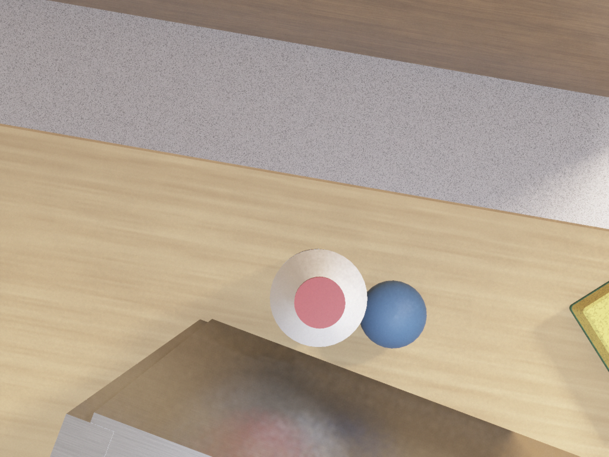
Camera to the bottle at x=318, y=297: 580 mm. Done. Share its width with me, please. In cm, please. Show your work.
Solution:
Depth = 58.0 cm (from the question)
Edge pixels: (275, 276), (361, 319)
Apparent size = √((361 - 275)² + (319 - 276)²) = 96 px
Focal length ≈ 930 px
Real size = depth · apparent size / focal length = 58.0 · 96 / 930 = 6.0 cm
